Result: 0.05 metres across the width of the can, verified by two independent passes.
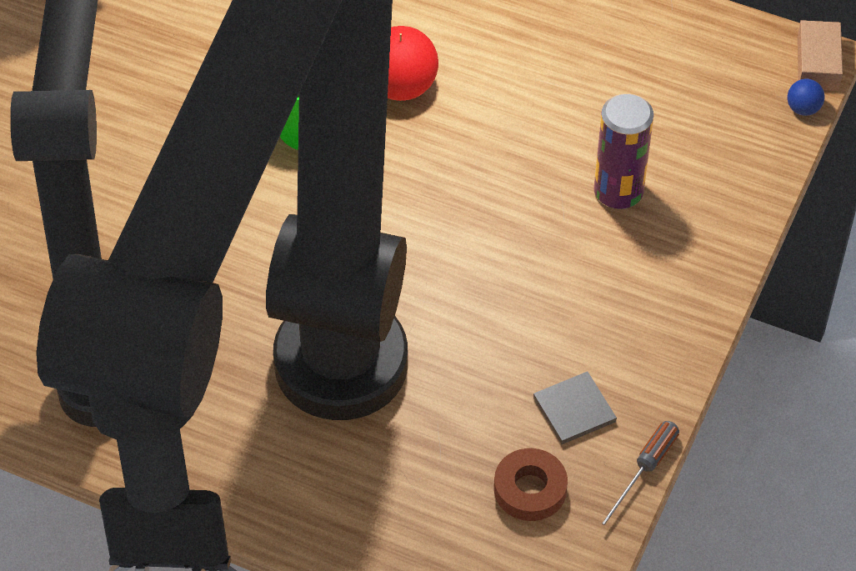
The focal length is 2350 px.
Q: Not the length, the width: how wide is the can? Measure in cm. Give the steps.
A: Actual span = 5.0 cm, as given
Answer: 5.0 cm
